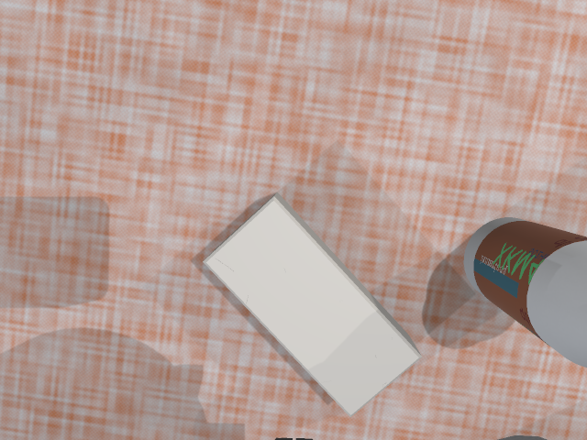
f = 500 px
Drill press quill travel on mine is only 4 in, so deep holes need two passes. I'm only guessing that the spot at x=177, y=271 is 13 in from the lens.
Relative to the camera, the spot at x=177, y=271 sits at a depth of 10 in.
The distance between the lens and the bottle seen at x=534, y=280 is 7 in.
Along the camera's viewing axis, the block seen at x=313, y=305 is 9 in out.
